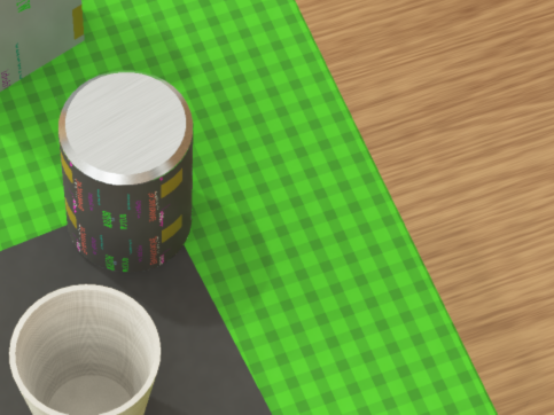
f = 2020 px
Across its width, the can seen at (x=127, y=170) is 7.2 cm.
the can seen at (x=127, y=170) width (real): 7.2 cm.
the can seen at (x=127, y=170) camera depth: 109.4 cm.
